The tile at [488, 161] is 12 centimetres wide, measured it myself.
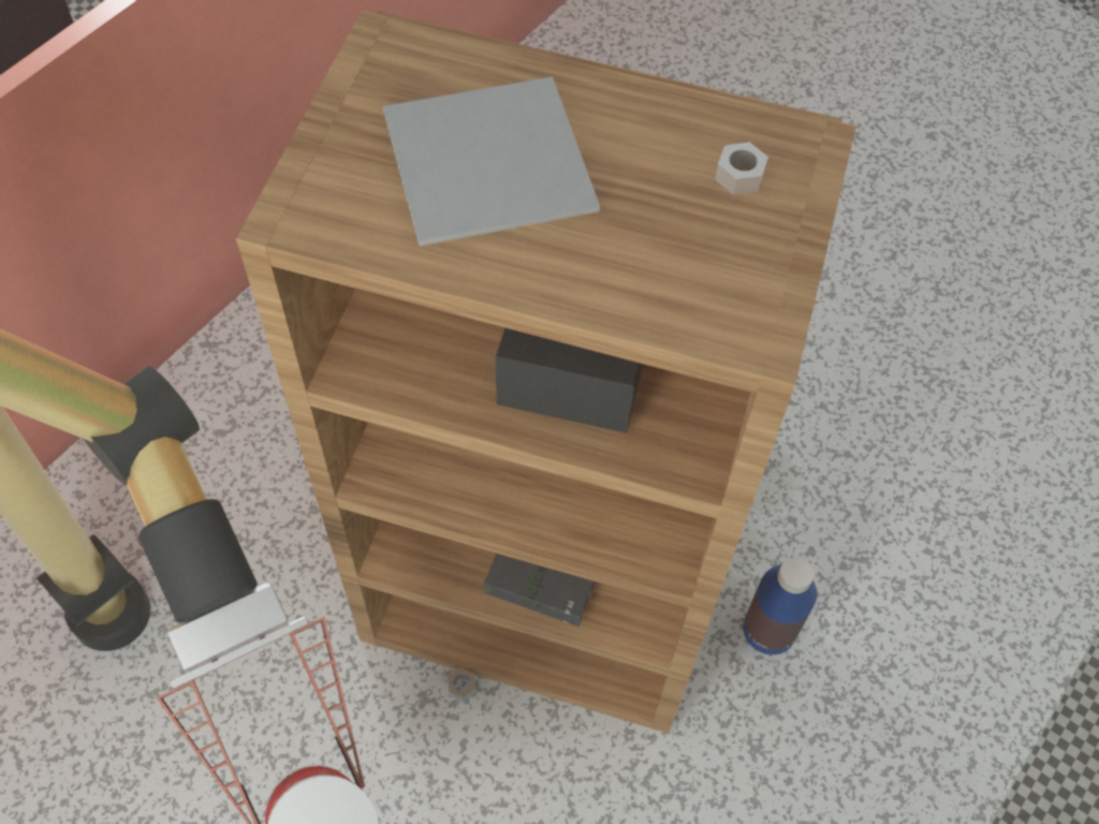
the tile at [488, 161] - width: 12 centimetres
